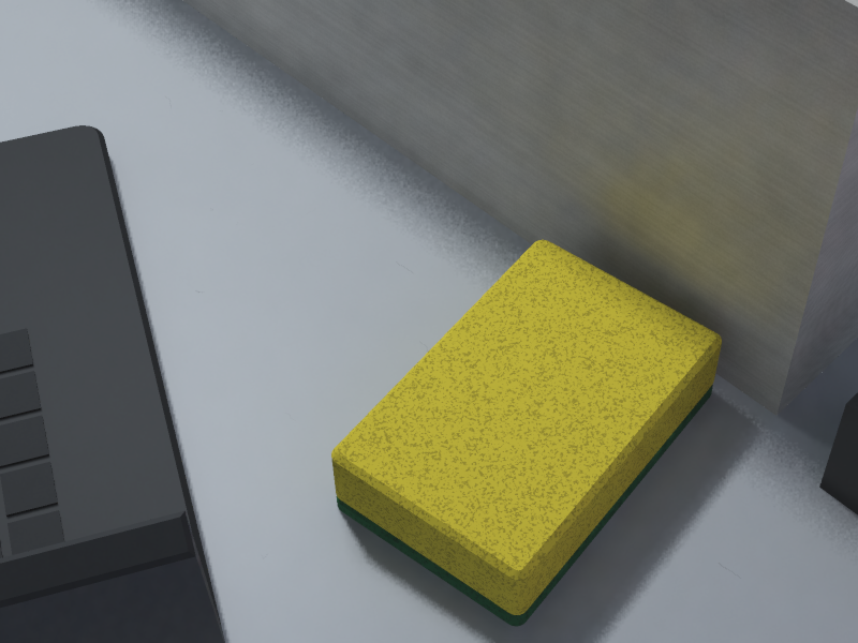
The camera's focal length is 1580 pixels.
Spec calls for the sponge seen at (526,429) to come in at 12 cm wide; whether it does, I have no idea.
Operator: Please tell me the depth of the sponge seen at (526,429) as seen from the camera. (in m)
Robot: 0.486 meters
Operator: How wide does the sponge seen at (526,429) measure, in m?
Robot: 0.078 meters
